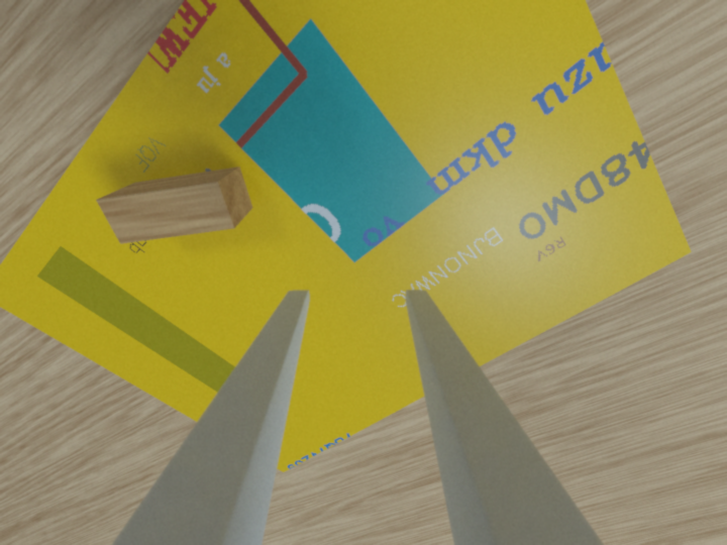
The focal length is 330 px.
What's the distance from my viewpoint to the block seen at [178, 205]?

151mm

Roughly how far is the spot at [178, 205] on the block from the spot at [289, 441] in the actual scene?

224mm

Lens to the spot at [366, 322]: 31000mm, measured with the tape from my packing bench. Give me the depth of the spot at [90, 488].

331mm

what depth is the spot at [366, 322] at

It looks closer to 222mm, so I'd double-check that 31000mm.

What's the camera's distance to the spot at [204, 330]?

227mm

